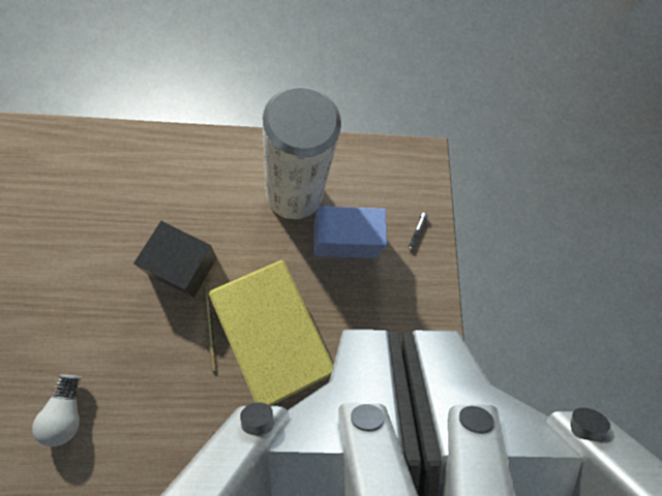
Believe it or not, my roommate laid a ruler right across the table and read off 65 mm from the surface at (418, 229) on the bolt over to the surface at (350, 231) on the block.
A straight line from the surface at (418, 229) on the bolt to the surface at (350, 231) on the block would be 65 mm long.
